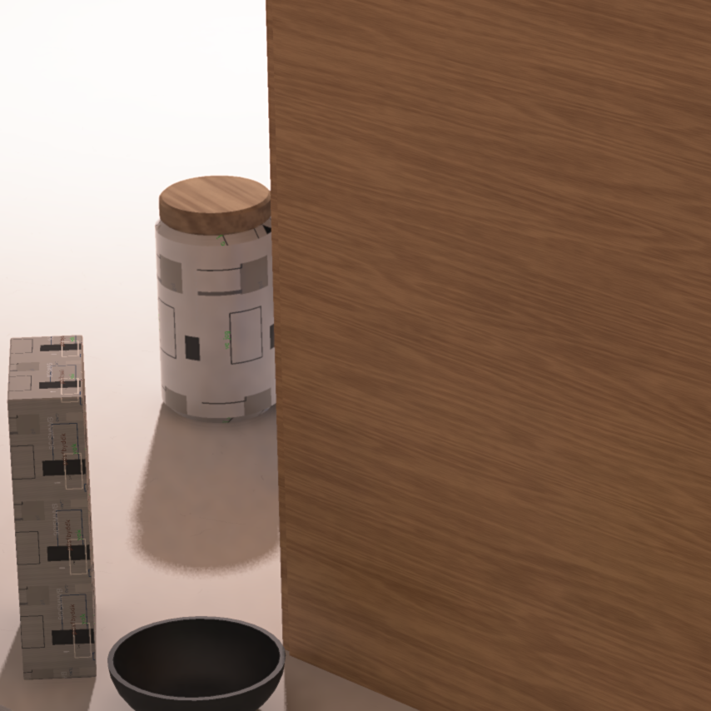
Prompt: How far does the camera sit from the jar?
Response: 2.24 m

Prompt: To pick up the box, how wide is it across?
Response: 0.04 m

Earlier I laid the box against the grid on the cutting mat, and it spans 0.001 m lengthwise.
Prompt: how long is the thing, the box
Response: Roughly 0.19 m. The 0.001 m figure must have the wrong number or unit.

